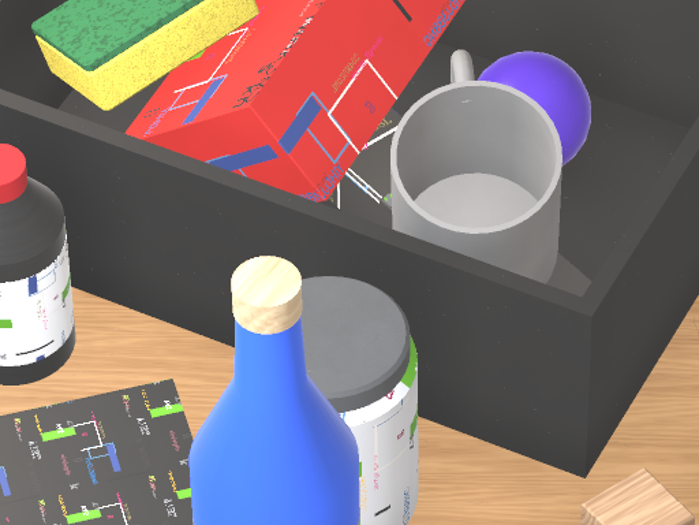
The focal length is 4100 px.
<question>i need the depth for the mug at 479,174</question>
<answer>2.12 m</answer>
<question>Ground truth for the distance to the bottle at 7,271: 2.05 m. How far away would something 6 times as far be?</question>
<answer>12.3 m</answer>
